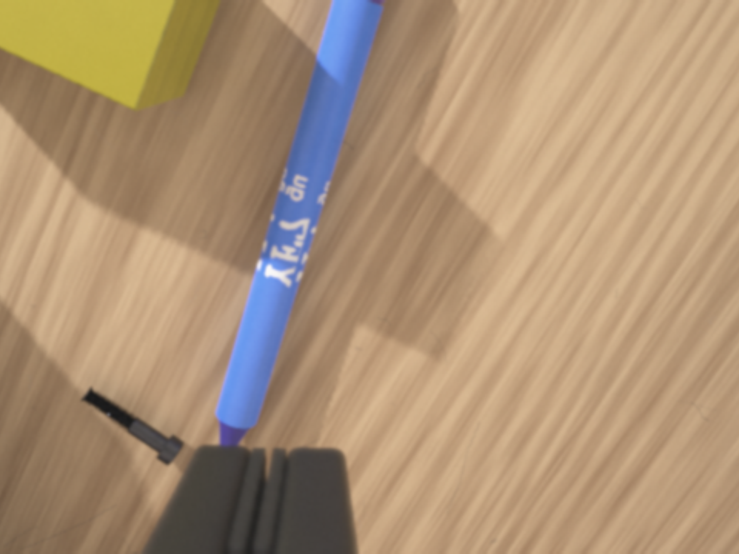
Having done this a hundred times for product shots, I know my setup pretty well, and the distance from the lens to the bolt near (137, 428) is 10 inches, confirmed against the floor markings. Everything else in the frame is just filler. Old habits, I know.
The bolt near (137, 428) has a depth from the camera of 10 inches.
